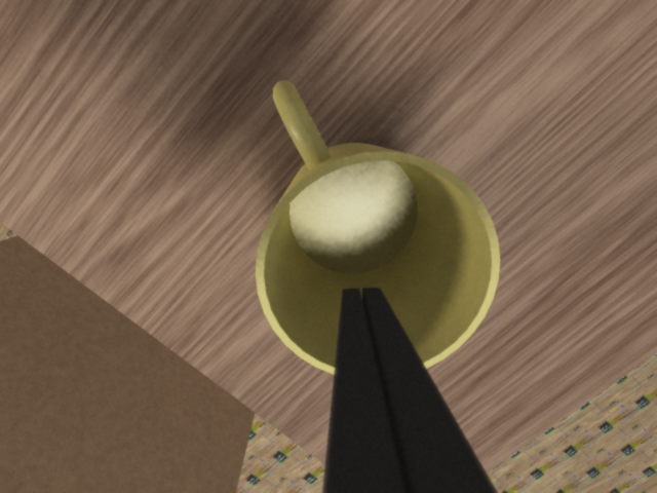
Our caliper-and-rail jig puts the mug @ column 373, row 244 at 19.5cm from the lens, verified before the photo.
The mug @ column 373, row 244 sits 19.5cm from the camera.
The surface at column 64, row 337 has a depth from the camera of 47.6cm.
